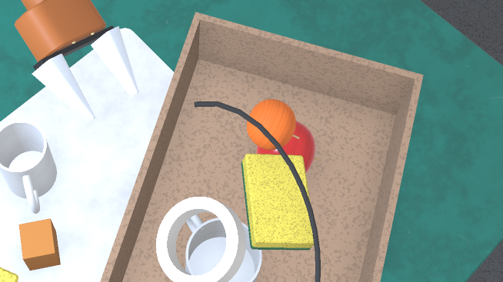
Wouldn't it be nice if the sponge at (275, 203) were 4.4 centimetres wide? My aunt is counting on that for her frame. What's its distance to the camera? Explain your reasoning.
Actual size: about 7.1 cm
Endpoints: (245, 205), (303, 199)
Size in pixels = sqrt((303 - 245)^2 + (205 - 199)^2) = 58 px
Focal length: about 910 px
Depth = focal length * actual size / size in pixels = 910 * 7.1 / 58 = 111.4 cm
